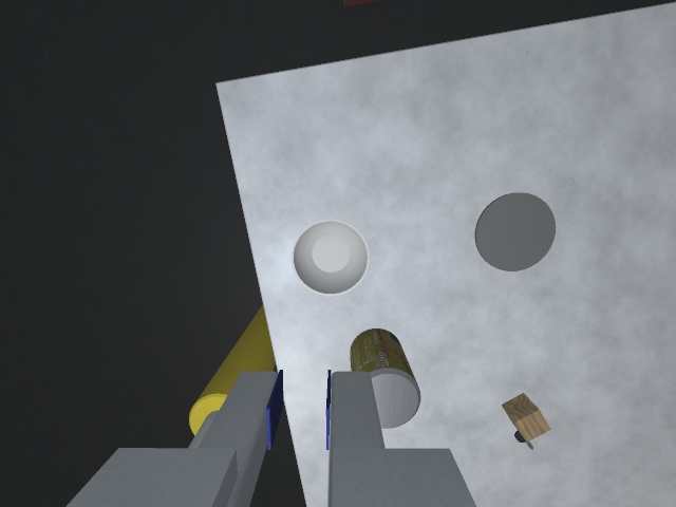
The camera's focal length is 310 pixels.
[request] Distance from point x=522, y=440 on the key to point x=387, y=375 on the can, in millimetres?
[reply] 305 mm
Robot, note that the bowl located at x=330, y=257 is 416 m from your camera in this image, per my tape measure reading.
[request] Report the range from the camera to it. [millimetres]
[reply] About 416 mm, going by the photo. Is 416 m a typo?
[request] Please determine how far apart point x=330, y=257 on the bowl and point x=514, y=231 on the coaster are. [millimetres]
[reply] 246 mm
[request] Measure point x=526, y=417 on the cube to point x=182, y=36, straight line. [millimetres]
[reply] 1477 mm
